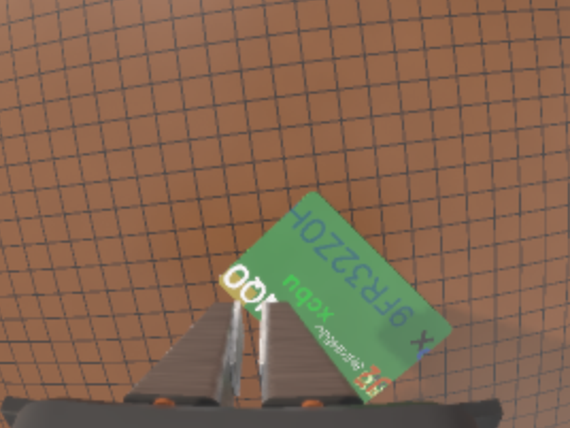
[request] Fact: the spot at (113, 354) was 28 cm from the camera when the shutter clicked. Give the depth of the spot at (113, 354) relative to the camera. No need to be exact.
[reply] 28 cm
